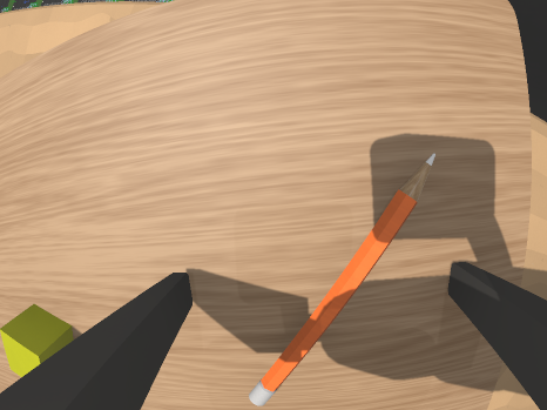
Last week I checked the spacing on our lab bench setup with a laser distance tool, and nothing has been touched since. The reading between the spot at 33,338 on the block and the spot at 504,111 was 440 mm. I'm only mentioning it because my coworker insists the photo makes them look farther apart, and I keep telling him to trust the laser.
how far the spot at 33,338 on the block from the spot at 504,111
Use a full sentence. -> The direct distance between the spot at 33,338 on the block and the spot at 504,111 works out to 440 mm.
